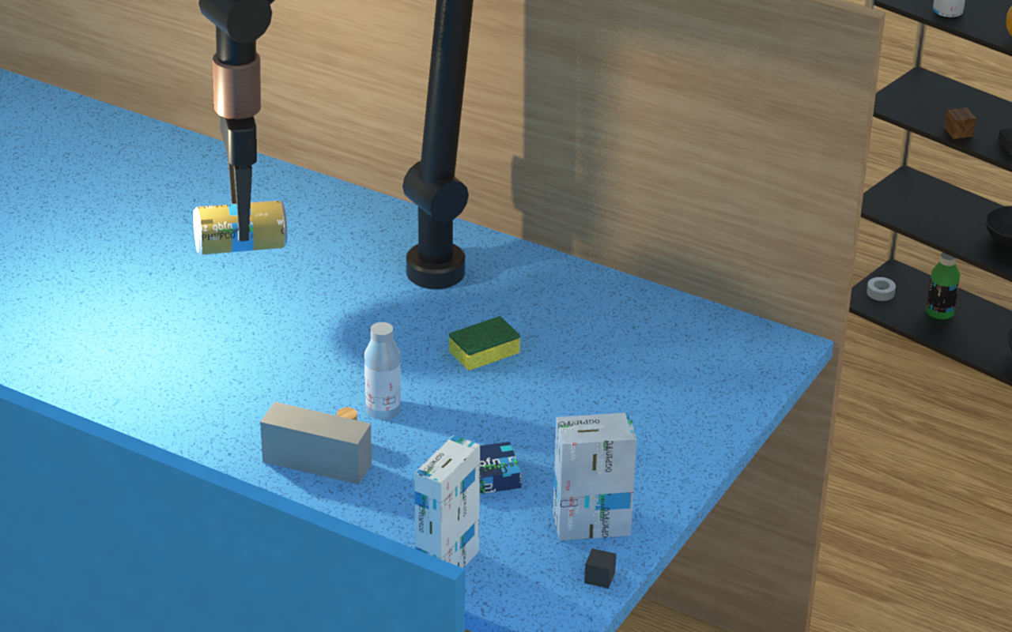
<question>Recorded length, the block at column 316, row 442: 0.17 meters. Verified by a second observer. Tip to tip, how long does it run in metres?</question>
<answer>0.17</answer>
